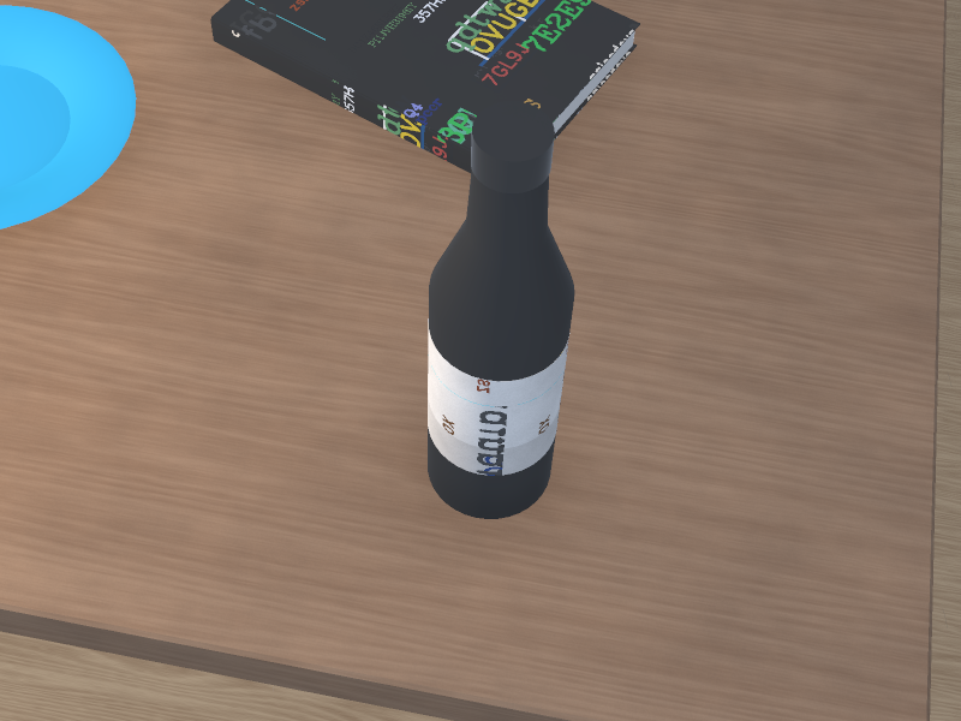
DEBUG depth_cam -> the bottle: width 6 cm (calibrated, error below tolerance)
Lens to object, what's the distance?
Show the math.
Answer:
Actual span: about 6.0 cm (your figure)
Edge pixels: (428, 308), (571, 311)
Span in pixels = sqrt((571 - 428)^2 + (311 - 308)^2) = 143 px
Focal length: about 1530 px
Distance from the camera = focal length * actual span / span in pixels = 1530 * 6.0 / 143 = 64.2 cm
